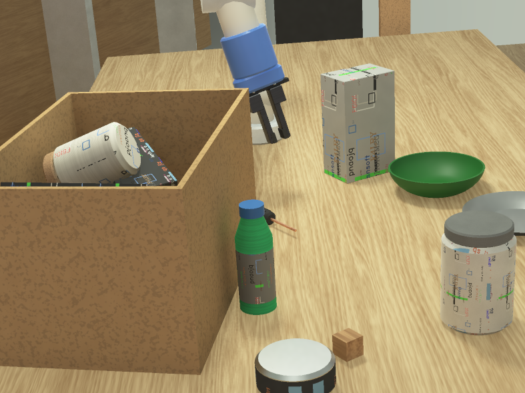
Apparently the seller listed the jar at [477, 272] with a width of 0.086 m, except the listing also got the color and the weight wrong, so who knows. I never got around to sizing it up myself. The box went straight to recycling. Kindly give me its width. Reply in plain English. roughly 0.079 m
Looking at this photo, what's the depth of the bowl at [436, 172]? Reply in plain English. Close to 1.568 m.
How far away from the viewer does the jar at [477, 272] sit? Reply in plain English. It's 1.077 m away.
